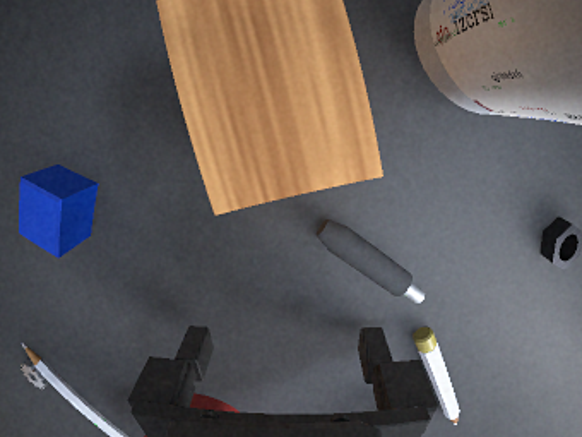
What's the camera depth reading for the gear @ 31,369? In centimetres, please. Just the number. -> 14.1
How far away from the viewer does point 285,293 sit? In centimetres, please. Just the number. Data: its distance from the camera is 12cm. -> 12
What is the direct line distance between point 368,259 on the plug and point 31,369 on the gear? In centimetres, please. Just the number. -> 23.8
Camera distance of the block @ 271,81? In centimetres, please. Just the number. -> 6
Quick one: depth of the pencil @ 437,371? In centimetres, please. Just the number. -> 12
